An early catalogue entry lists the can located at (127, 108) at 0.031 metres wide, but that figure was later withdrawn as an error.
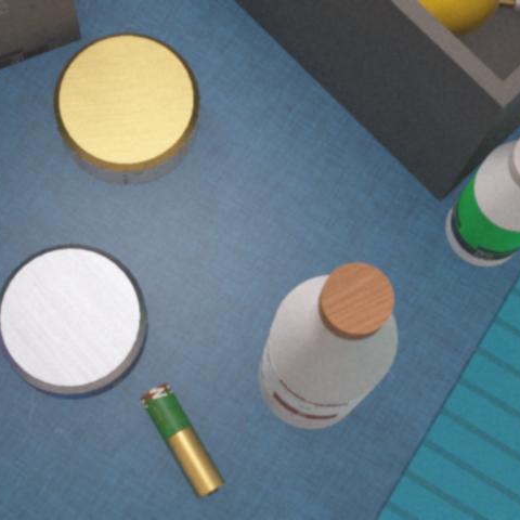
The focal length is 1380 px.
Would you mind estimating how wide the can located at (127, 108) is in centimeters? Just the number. 8.4
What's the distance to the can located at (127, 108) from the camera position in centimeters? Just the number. 79.5
